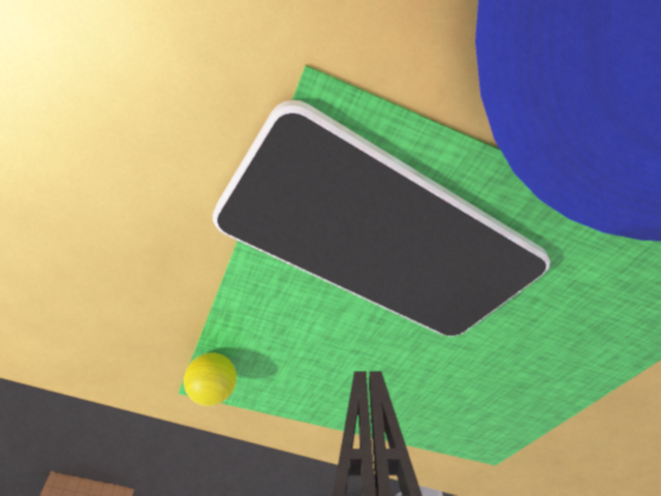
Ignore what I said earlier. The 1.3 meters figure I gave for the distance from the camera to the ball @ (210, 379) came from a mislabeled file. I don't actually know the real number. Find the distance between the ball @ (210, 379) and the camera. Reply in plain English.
The camera sees the ball @ (210, 379) at a depth of 0.268 meters.
